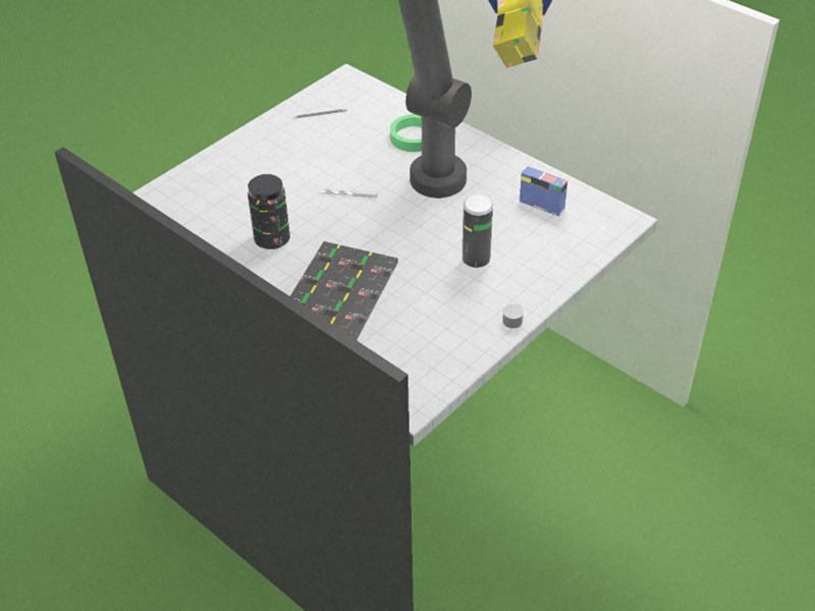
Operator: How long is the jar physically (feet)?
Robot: 0.5 feet
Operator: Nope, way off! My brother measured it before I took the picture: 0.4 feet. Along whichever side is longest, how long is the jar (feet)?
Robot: 0.4 feet
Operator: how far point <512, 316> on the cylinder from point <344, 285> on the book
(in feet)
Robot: 0.9 feet
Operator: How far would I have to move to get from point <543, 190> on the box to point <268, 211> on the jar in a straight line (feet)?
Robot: 1.5 feet
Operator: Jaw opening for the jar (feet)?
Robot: 0.2 feet
